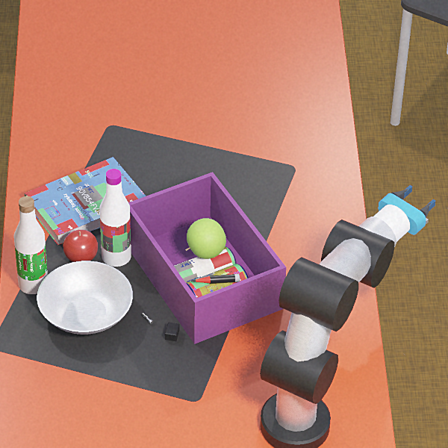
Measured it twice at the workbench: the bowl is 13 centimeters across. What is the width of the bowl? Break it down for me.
Physical size ≈ 13.0 cm (from the question)
No estimate is needed, so the answer is 13.0 cm.
